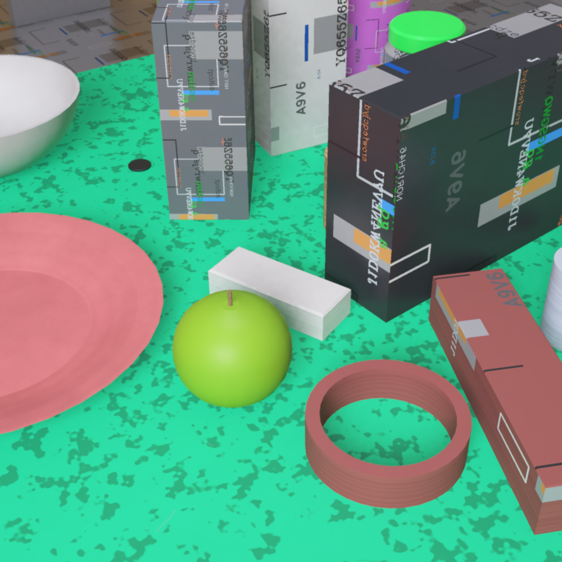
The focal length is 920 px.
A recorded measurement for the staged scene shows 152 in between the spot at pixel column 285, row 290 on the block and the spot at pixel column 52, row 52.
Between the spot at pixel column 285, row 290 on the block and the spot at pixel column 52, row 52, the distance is 152 in.
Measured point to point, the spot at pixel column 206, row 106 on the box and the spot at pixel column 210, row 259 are 5.7 in apart.
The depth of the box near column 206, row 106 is 34.2 in.
